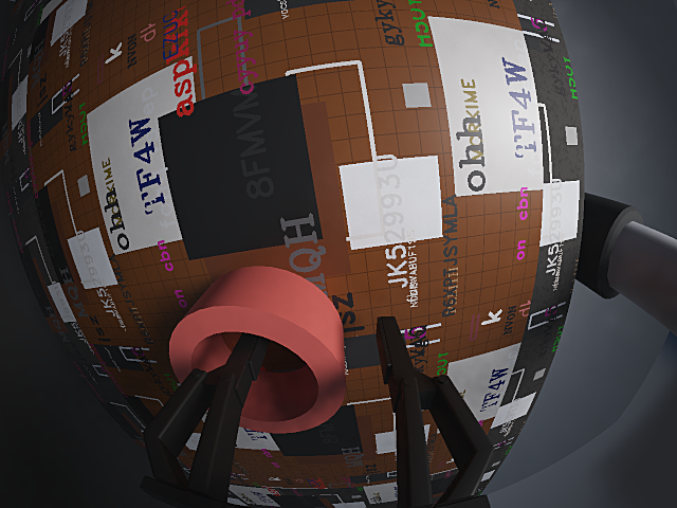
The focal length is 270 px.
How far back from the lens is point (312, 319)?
It's about 132 mm away.
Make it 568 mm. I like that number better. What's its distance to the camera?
132 mm from the camera.
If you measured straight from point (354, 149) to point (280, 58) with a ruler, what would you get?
Estimated: 68 mm.
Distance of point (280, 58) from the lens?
118 mm, roughly.
